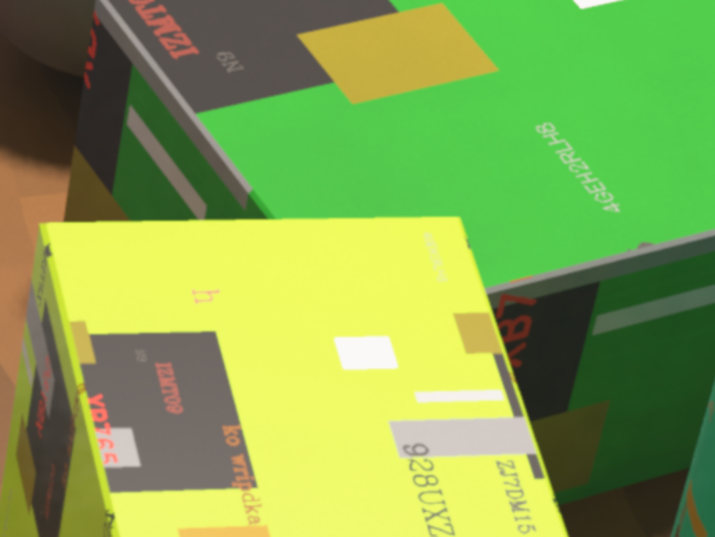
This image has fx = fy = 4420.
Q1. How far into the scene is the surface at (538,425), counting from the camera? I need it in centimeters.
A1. Approx. 81.3 centimetres

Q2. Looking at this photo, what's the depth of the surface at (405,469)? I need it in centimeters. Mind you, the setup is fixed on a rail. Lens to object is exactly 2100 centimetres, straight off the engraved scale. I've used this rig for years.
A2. That 2100 centimetres doesn't fit this picture. I'd estimate 61.2 centimetres.

